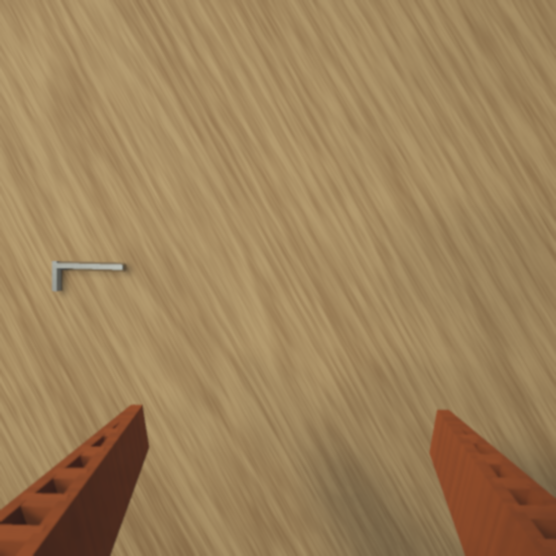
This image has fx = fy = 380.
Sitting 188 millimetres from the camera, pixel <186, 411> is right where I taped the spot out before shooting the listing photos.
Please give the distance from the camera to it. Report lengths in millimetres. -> 188 millimetres
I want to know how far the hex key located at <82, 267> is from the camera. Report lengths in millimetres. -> 189 millimetres
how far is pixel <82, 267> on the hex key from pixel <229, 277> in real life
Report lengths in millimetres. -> 75 millimetres
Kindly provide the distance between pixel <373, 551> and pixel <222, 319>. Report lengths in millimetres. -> 130 millimetres
